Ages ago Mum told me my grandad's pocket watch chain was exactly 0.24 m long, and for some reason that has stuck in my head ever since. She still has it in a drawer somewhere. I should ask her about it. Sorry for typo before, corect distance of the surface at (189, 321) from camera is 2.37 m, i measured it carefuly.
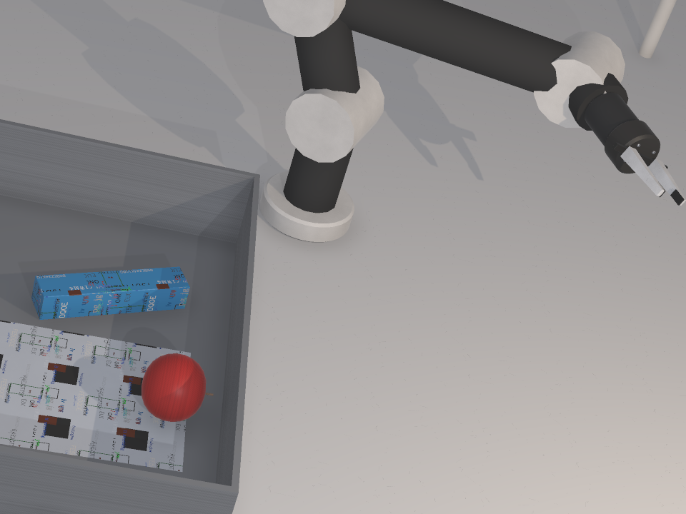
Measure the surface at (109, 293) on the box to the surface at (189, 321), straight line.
0.14 m
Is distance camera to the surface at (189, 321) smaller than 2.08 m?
No
